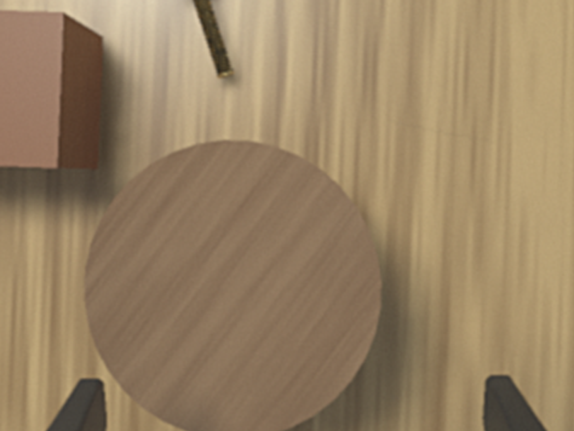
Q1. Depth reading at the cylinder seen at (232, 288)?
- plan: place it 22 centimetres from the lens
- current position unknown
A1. 18.4 centimetres

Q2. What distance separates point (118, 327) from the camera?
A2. 18.6 centimetres

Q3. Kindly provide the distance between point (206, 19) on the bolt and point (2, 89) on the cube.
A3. 5.8 centimetres

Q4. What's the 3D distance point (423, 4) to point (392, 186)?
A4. 5.1 centimetres

